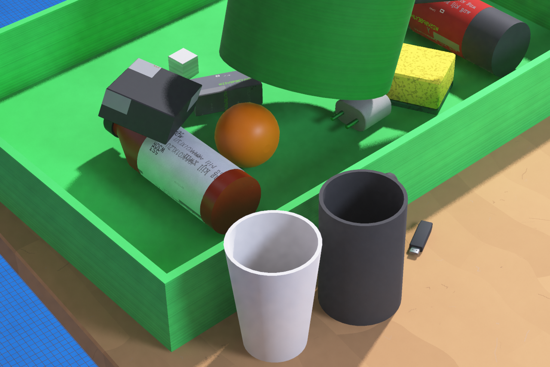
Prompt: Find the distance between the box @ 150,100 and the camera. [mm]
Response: about 1115 mm

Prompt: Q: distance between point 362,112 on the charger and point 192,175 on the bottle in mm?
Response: about 202 mm

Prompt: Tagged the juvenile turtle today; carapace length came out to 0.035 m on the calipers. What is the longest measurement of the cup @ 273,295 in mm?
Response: about 119 mm

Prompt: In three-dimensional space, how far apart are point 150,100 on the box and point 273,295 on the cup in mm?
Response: about 255 mm

